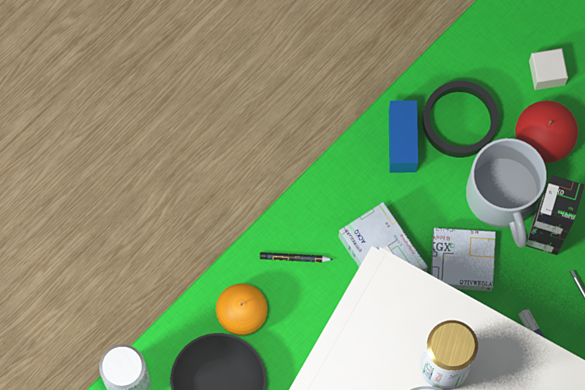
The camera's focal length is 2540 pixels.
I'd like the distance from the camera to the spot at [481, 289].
~3.08 meters
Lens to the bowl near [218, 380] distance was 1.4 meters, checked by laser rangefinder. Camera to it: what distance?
1.4 meters
